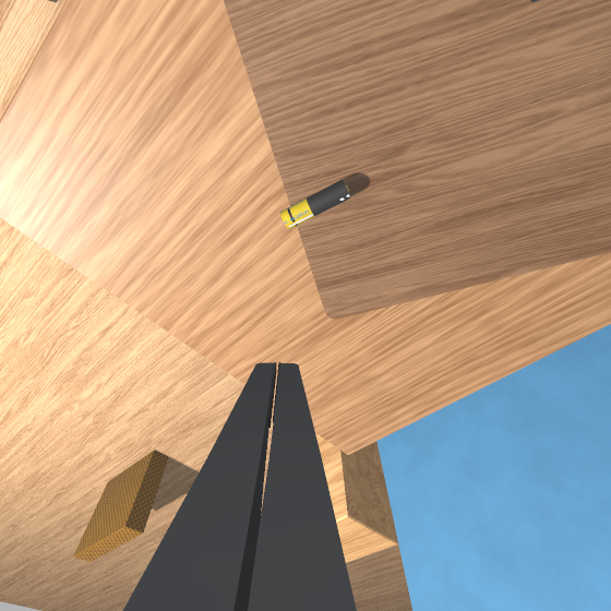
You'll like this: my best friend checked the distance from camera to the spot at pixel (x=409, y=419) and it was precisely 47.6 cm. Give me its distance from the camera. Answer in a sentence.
The z-distance from the camera to the spot at pixel (x=409, y=419) is 47.6 cm.

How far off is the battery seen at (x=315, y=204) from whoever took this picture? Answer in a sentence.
Seen from the camera, the battery seen at (x=315, y=204) lies at a depth of 28.3 cm.

